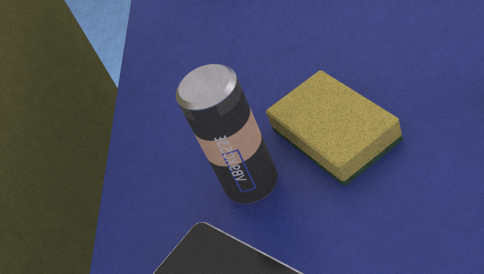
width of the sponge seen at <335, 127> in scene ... 78 millimetres.
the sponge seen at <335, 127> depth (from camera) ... 596 millimetres.
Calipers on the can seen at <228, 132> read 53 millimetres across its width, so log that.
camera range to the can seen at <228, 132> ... 554 millimetres.
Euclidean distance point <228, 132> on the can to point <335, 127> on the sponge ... 119 millimetres.
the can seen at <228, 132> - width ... 53 millimetres.
